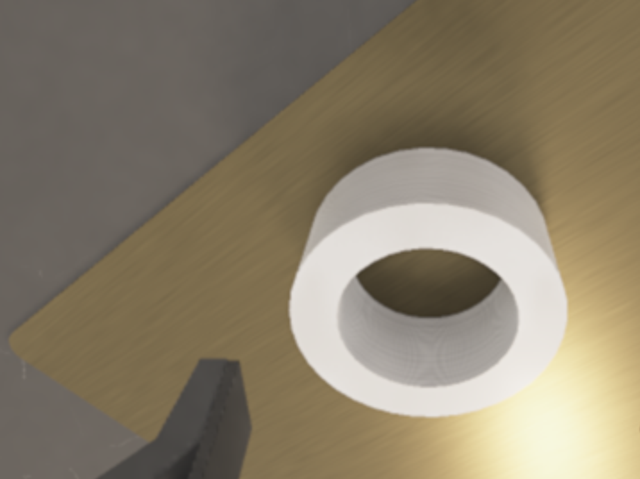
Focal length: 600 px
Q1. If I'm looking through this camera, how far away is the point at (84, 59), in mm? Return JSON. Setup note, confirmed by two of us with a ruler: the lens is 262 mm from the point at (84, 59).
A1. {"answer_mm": 262}

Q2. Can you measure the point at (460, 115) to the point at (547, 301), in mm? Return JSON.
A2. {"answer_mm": 84}

